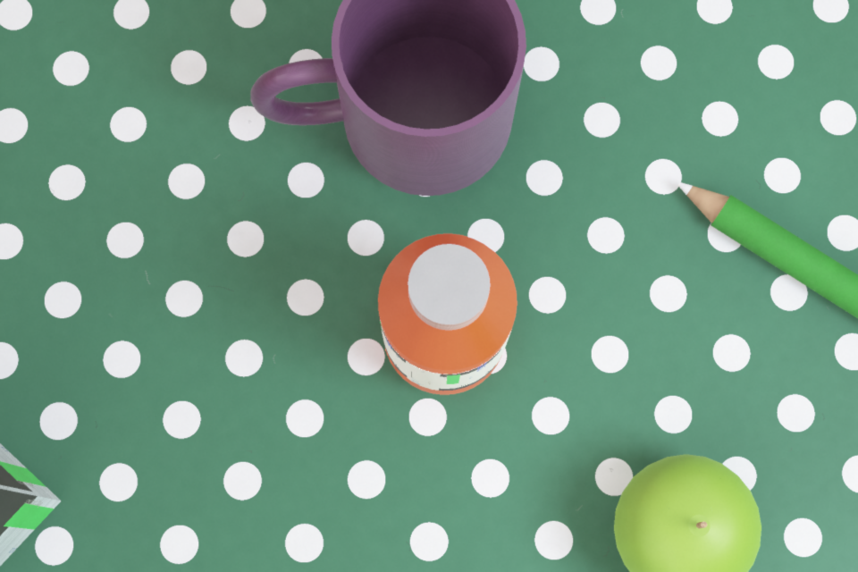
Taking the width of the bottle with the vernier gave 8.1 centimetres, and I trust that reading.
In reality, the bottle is 8.1 centimetres wide.
